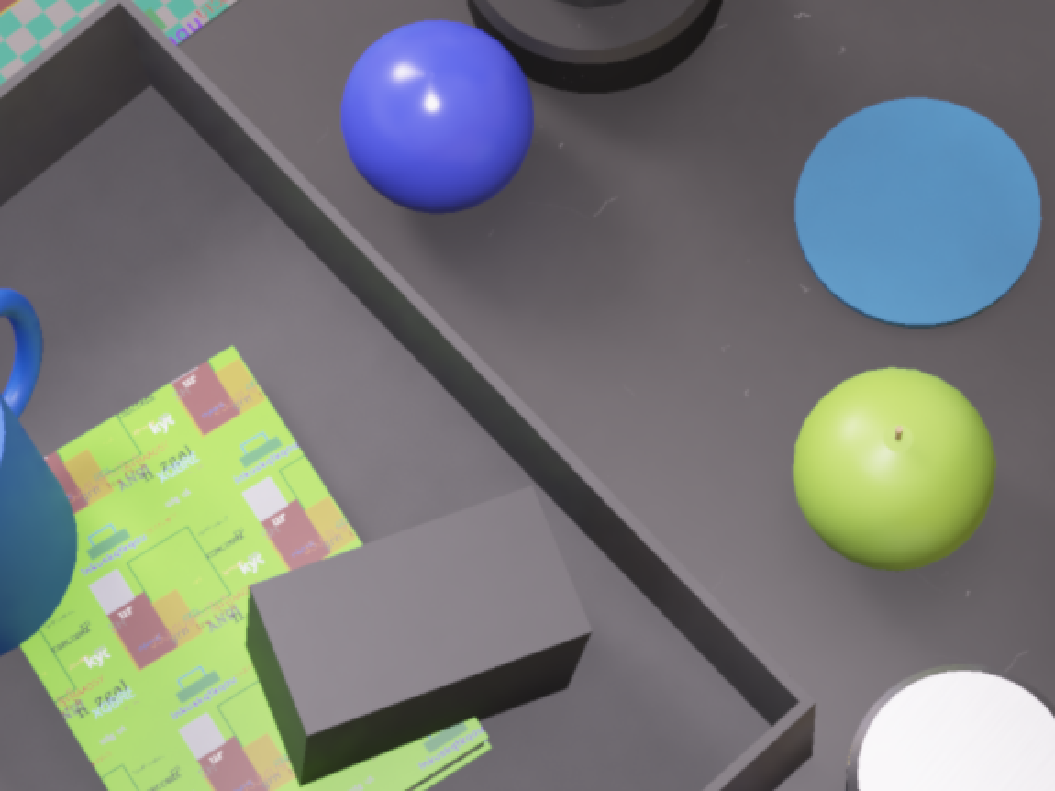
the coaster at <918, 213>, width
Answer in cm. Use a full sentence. The coaster at <918, 213> measures 9.5 cm across.
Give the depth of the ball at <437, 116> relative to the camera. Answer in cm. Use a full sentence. The range from the camera to the ball at <437, 116> is 128.8 cm.
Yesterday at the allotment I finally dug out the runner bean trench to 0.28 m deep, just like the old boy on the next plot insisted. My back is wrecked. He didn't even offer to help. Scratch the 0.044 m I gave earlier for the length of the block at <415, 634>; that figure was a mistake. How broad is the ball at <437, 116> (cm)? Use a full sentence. The ball at <437, 116> measures 7.2 cm across.
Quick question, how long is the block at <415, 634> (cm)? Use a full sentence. Along its longest axis, the block at <415, 634> measures 11.7 cm.
